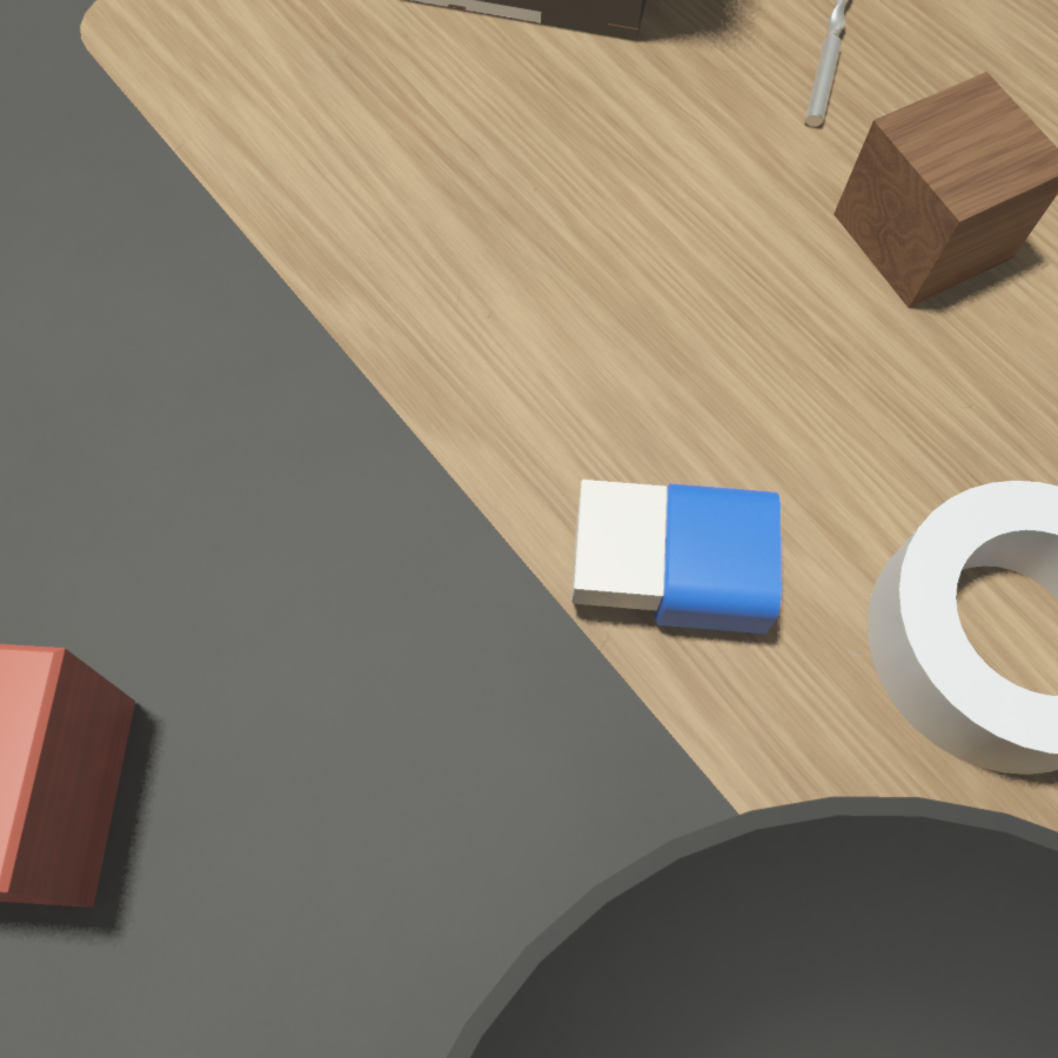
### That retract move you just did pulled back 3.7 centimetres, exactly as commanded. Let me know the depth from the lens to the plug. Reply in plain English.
It's 19.9 centimetres away.

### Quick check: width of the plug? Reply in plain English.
It's about 2.7 centimetres across.

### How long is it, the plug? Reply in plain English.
Around 3.8 centimetres long.

